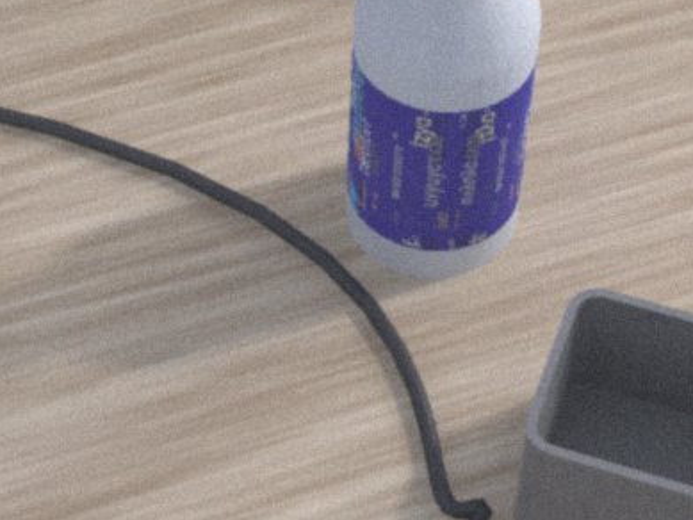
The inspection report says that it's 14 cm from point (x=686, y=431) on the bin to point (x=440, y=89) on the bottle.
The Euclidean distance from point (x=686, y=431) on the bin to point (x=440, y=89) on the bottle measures 14 cm.
